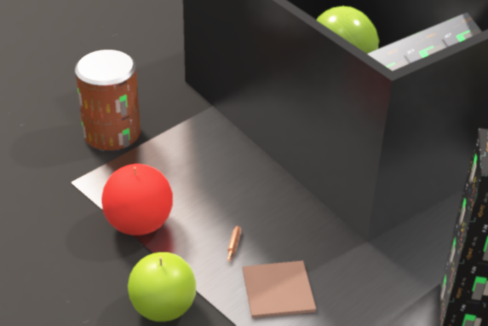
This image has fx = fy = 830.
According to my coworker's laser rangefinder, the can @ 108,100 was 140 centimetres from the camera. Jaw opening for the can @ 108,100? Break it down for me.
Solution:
Depth = 140.0 cm (from the question)
Endpoints: (79, 102), (137, 98)
Size in the image = √((137 - 79)² + (102 - 98)²) = 58 px
True size = depth · size in the image / focal length = 140.0 · 58 / 830 = 9.8 cm
